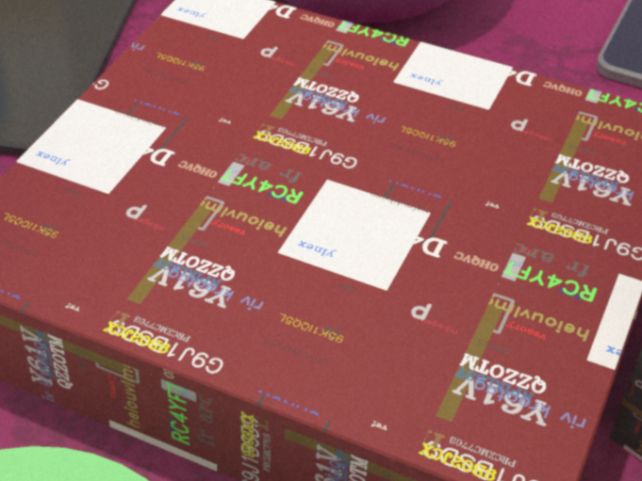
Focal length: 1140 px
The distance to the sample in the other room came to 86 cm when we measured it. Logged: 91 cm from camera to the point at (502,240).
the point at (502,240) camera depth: 91 cm
